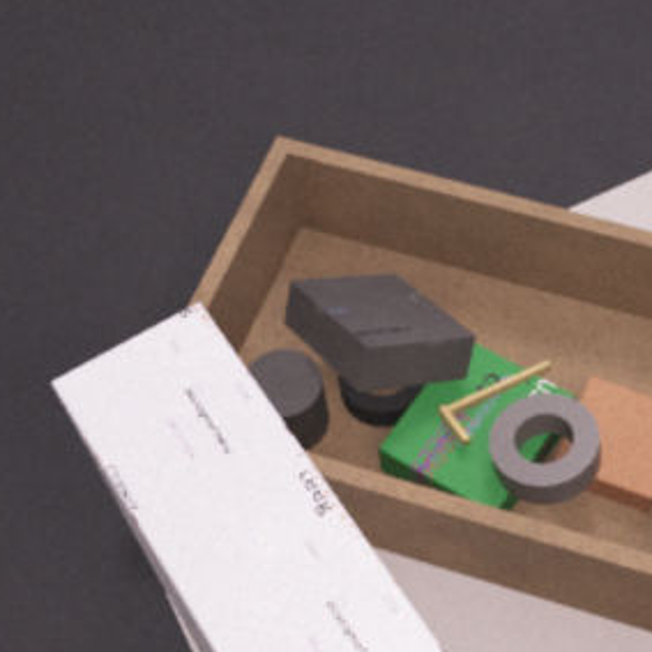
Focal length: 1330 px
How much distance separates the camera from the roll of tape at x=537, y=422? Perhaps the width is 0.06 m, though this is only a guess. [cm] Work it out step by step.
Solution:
Actual span ≈ 5.7 cm
Edge pixels: (491, 449), (600, 449)
Span in pixels = 600 − 491 = 109 px
Distance from the camera = focal length × actual span / span in pixels = 1330 × 5.7 / 109 = 69.6 cm
